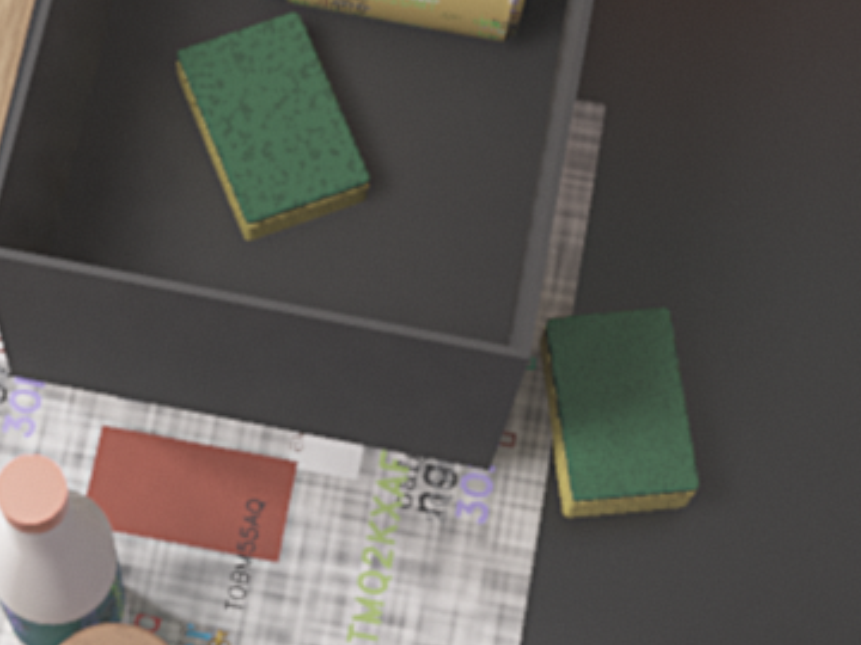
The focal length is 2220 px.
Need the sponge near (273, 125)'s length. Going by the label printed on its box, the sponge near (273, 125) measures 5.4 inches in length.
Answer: 5.4 inches
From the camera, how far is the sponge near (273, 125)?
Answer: 56.1 inches
